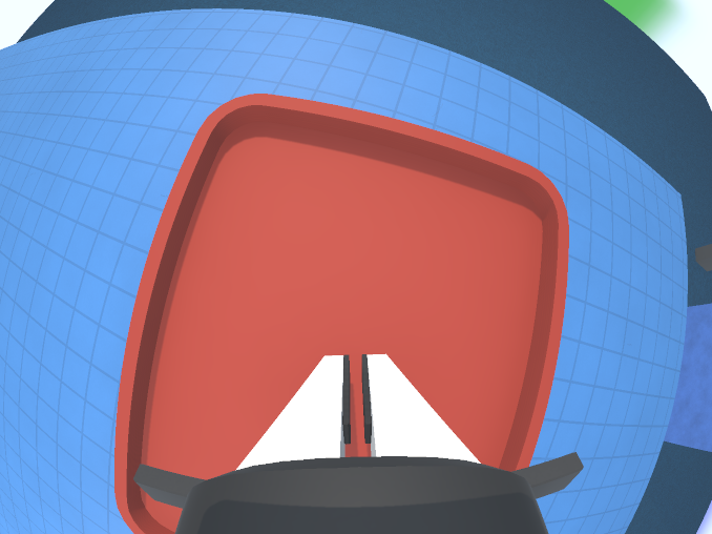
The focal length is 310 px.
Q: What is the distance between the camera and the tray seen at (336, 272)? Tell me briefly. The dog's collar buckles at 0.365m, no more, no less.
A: The scene depth at the tray seen at (336, 272) is 0.122m.
